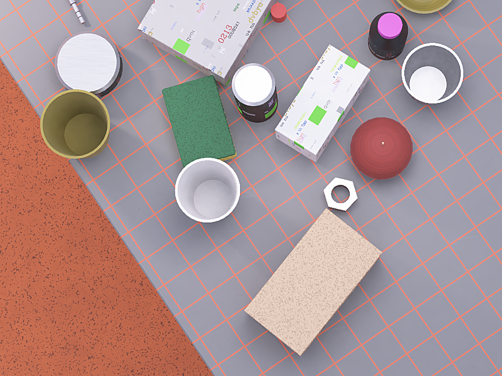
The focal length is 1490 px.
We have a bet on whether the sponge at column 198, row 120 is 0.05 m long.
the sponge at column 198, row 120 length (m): 0.1
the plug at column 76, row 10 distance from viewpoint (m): 1.96
